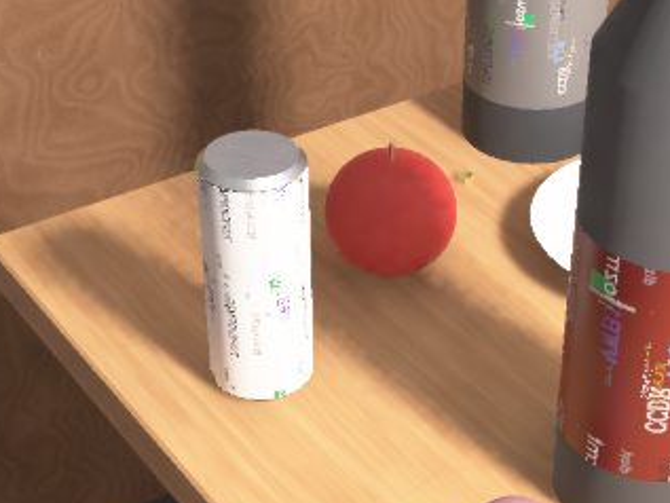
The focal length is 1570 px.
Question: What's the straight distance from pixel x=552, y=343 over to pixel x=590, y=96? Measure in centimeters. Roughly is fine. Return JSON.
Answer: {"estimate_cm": 24}

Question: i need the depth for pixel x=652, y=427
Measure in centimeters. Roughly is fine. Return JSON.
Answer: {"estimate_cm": 68}

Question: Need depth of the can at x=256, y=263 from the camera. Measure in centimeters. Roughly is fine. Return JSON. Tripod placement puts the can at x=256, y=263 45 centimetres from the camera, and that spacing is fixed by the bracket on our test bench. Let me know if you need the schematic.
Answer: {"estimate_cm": 45}

